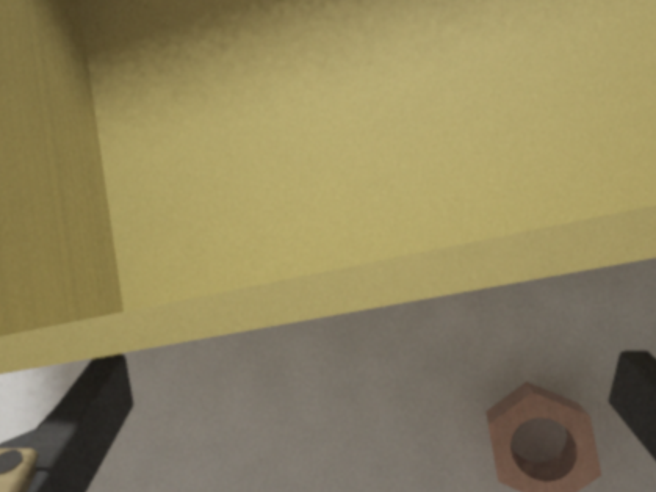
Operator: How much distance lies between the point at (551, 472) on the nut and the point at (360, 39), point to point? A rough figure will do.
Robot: 5 inches
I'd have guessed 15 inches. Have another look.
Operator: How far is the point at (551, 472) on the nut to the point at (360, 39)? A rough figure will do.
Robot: 5 inches
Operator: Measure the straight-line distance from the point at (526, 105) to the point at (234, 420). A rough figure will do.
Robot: 5 inches
